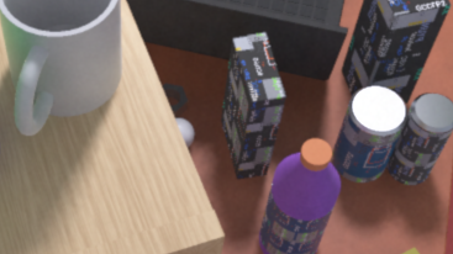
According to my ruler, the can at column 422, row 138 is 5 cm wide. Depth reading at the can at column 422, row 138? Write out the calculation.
Real span = 5.0 cm (as stated)
Endpoints: (403, 129), (442, 149)
Span in the image = sqrt((442 - 403)^2 + (149 - 129)^2) = 44 px
Focal length ≈ 990 px
Distance from the camera = focal length * real span / span in the image = 990 * 5.0 / 44 = 112.5 cm
